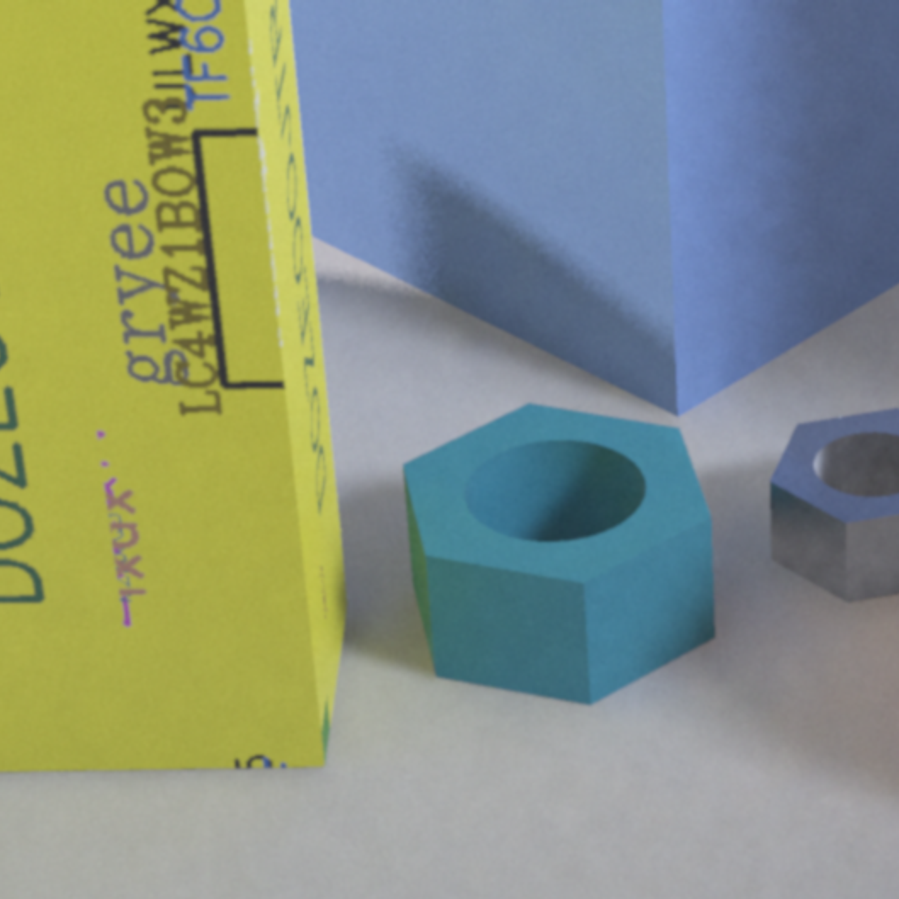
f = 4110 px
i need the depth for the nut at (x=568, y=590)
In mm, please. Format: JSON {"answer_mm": 539}
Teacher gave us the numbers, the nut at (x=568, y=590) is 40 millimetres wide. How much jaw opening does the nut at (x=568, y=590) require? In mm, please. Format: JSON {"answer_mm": 40}
